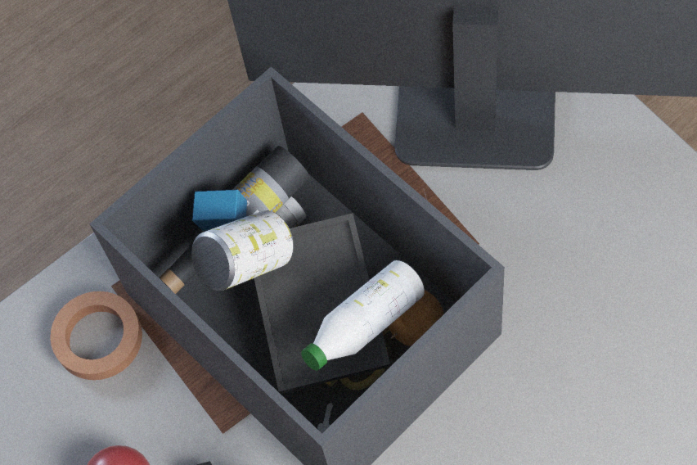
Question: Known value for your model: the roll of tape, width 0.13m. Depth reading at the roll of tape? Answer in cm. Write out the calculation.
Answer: Physical size = 13.0 cm (as stated)
Edge pixels: (58, 360), (133, 310)
Size in pixels = sqrt((133 - 58)^2 + (360 - 310)^2) = 90 px
Focal length: about 1510 px
Depth = focal length * physical size / size in pixels = 1510 * 13.0 / 90 = 218.1 cm
